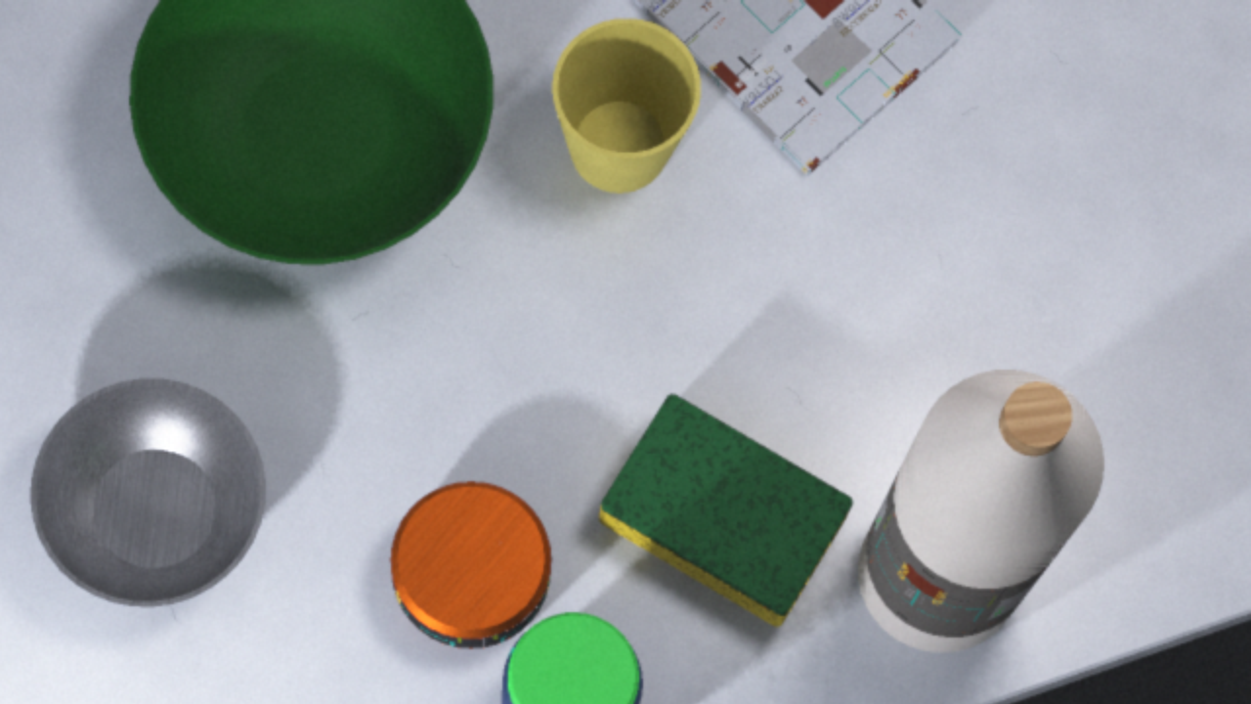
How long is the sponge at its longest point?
0.4 feet
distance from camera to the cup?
5.9 feet
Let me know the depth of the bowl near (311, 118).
5.9 feet
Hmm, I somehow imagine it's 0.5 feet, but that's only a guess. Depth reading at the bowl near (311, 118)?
5.9 feet
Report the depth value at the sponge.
5.6 feet
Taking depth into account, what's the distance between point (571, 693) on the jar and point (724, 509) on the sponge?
0.5 feet
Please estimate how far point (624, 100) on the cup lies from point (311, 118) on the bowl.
0.6 feet
